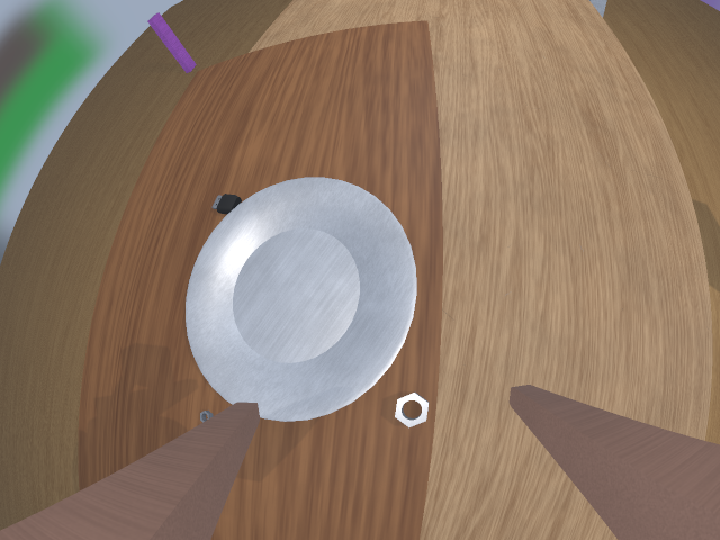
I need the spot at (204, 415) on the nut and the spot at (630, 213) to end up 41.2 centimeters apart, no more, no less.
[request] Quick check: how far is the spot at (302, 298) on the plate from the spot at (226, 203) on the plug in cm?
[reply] approx. 12.2 centimeters
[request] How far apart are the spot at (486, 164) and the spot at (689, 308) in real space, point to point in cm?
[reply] approx. 21.2 centimeters
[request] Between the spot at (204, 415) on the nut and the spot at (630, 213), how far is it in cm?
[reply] approx. 38.1 centimeters
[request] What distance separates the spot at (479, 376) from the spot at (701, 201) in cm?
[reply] approx. 140.4 centimeters
